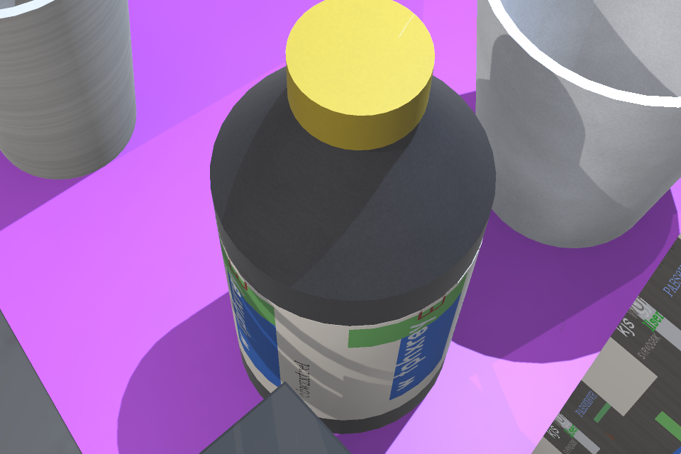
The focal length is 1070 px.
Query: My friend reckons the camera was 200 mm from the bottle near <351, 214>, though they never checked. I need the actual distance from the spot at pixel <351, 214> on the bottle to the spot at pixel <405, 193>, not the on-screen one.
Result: 13 mm
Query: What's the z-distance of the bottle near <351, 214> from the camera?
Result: 230 mm
